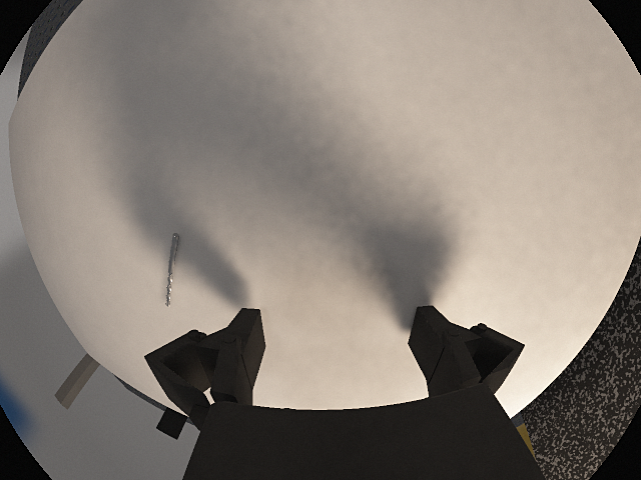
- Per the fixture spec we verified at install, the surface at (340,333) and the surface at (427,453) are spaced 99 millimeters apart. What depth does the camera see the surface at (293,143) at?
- approximately 85 millimeters
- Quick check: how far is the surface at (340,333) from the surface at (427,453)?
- 99 millimeters
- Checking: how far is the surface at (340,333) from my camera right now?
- approximately 127 millimeters
